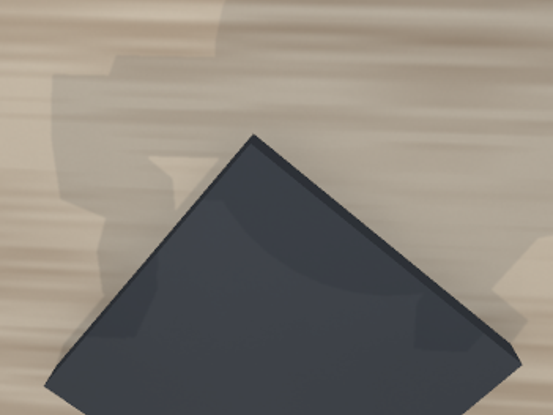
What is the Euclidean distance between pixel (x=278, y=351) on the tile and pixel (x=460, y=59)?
around 72 mm

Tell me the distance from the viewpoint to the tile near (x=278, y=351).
around 136 mm

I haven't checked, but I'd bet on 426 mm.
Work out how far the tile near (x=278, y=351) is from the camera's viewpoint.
around 136 mm

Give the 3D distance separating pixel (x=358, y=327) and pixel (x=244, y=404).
around 33 mm

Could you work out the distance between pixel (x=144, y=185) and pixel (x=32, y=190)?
around 25 mm

